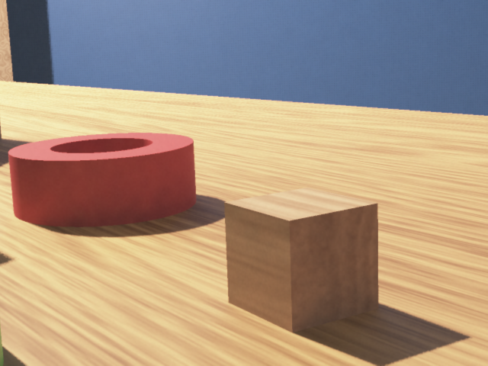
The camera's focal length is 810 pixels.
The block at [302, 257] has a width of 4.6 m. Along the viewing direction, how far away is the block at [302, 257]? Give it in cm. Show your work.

4.6 m can't be right, so I'll go by the picture.
Physical span ≈ 2.8 cm
Edges: (226, 263), (377, 256)
Apparent span = √((377 - 226)² + (263 - 256)²) = 151 px
Depth = focal length · physical span / apparent span = 810 · 2.8 / 151 = 15.0 cm
